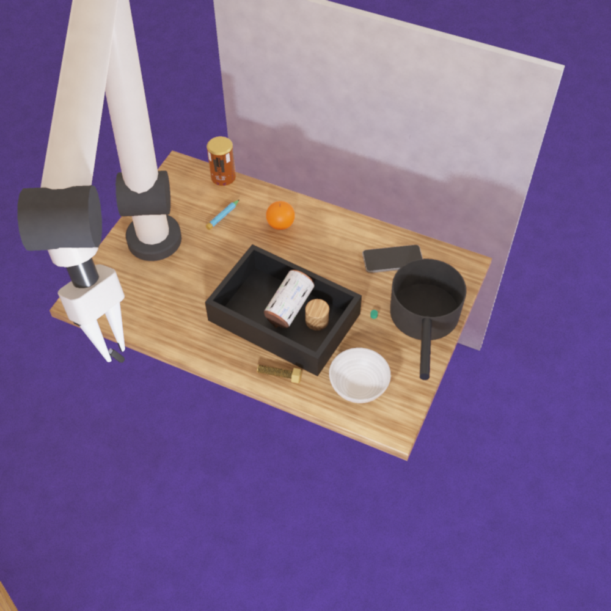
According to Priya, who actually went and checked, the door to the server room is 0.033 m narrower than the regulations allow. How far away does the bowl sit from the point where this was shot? approximately 1.94 m
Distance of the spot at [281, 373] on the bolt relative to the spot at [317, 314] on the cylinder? approximately 0.16 m
